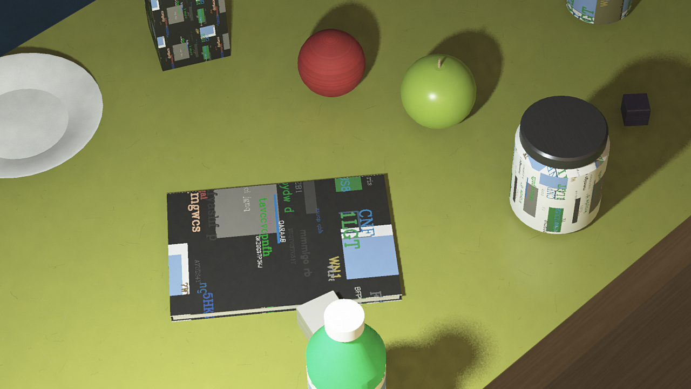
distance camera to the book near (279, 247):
53.7 inches.
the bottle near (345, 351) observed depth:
44.6 inches.
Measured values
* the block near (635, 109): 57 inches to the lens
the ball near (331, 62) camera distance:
57 inches.
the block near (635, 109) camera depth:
57 inches.
